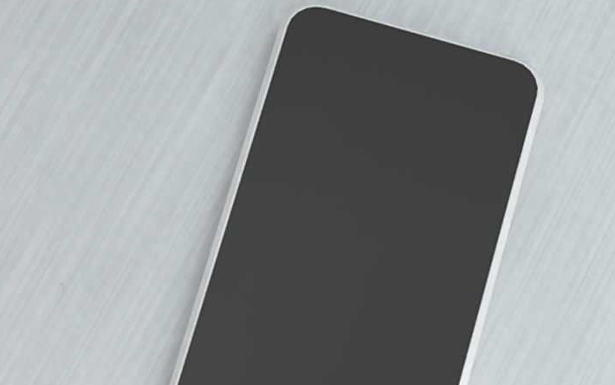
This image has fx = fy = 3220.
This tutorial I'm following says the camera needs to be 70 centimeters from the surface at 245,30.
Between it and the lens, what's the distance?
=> Approximately 86.8 centimeters.
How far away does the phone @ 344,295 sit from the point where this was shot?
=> 83.1 centimeters.
